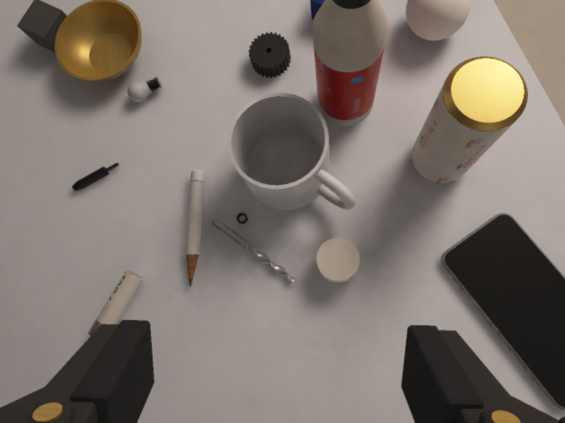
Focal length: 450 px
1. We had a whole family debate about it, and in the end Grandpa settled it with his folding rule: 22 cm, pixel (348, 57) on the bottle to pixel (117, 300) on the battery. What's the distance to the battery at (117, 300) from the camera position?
approximately 31.3 cm
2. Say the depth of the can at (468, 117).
approximately 22.1 cm
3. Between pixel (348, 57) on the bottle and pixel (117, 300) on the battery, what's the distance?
22 cm
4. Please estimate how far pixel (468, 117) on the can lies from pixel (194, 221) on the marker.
approximately 19.2 cm
